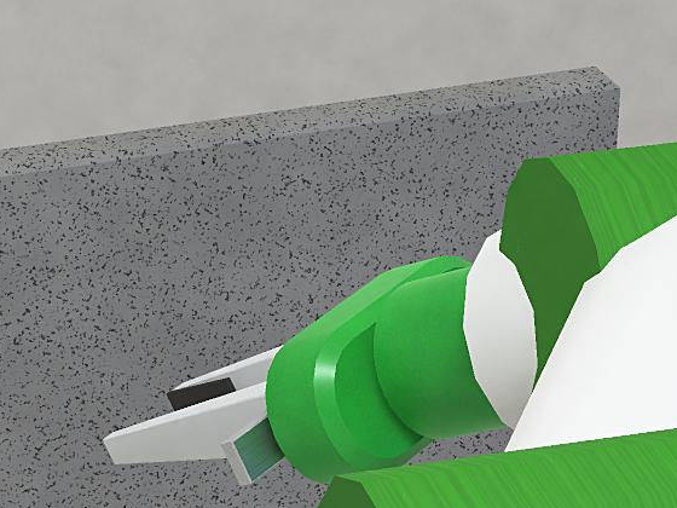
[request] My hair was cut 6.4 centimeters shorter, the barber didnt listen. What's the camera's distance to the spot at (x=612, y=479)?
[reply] It's about 72.5 centimeters away.
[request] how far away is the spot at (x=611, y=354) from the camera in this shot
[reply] 83.7 centimeters.
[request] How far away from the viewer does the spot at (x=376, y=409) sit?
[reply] It's about 106.2 centimeters away.
